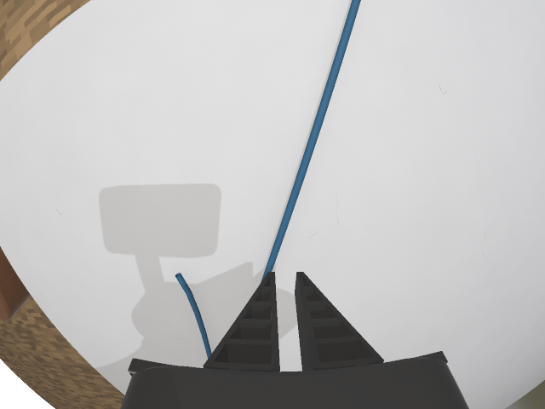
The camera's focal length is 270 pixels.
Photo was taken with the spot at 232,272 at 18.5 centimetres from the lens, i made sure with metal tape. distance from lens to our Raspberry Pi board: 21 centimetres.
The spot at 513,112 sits 13.7 centimetres from the camera.
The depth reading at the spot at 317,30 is 12.4 centimetres.
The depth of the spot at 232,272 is 18.5 centimetres.
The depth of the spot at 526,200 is 16.7 centimetres.
